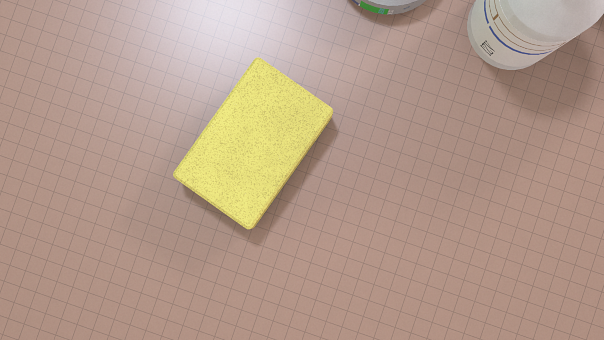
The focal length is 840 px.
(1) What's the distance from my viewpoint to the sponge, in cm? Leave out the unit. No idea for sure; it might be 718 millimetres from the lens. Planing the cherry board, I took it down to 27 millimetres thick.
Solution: 59.5
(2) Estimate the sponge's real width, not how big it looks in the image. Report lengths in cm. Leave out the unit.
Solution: 6.9
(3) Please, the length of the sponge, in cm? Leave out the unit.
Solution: 10.5
